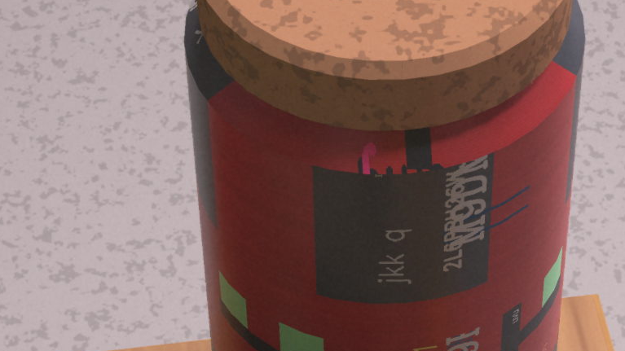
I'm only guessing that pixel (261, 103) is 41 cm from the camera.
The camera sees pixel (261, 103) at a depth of 35 cm.
